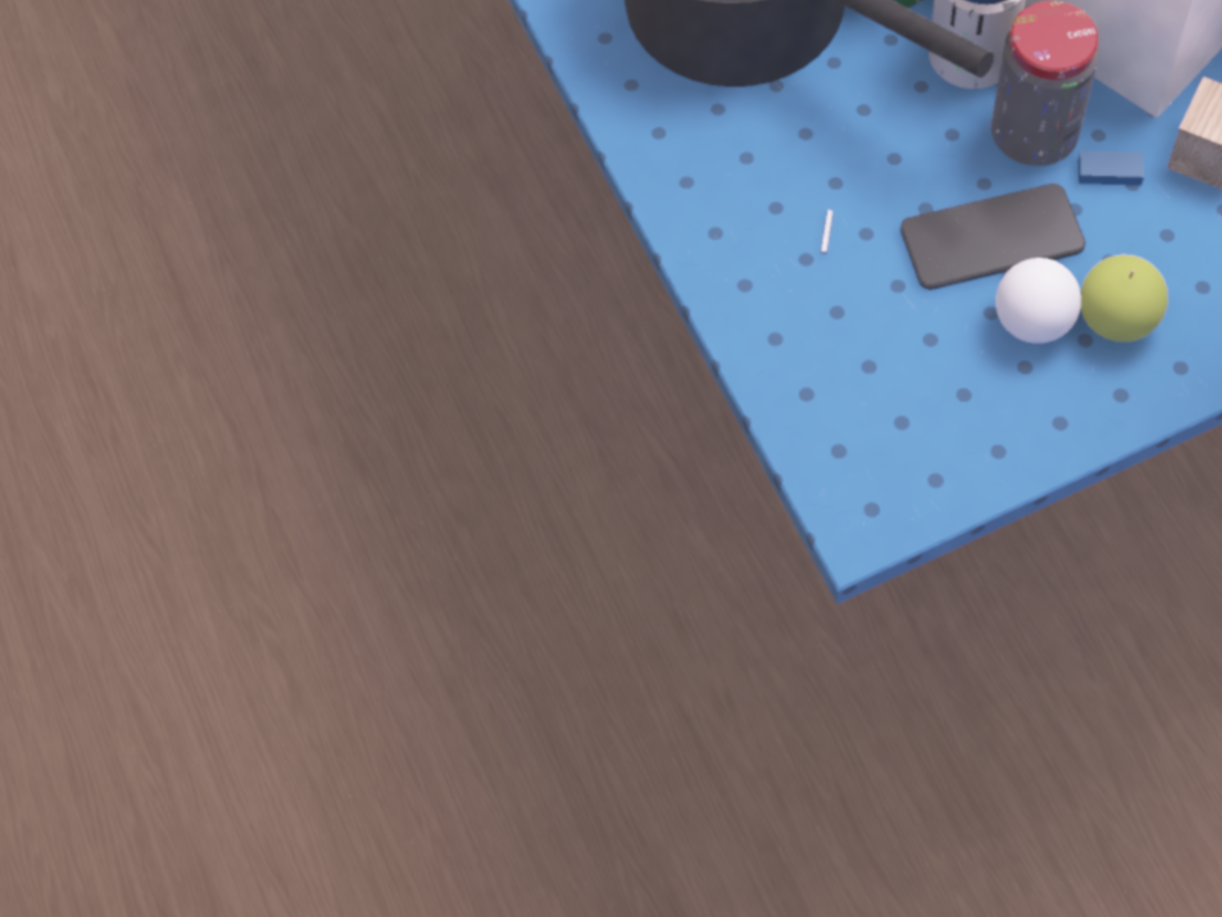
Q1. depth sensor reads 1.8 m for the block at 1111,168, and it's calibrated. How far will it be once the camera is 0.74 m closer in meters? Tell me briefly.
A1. Going by the figure you gave, it's 1.06 m.

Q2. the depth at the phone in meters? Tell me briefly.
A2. 1.77 m.

